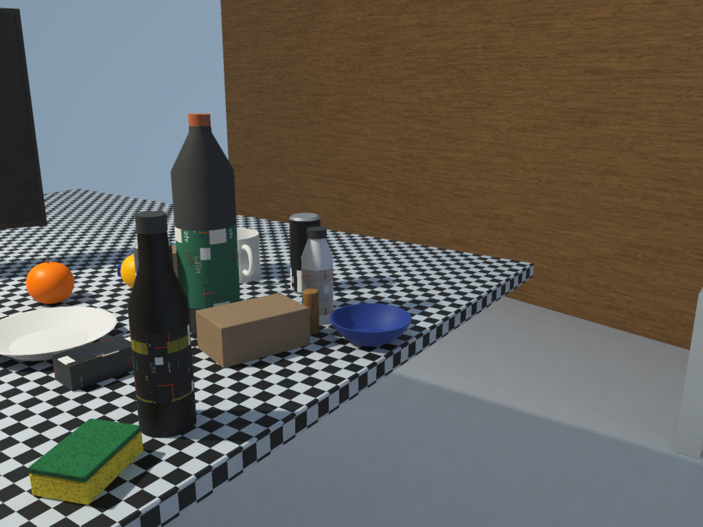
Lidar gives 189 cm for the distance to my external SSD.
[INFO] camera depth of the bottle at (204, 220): 91 cm
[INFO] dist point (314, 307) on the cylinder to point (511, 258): 314 cm
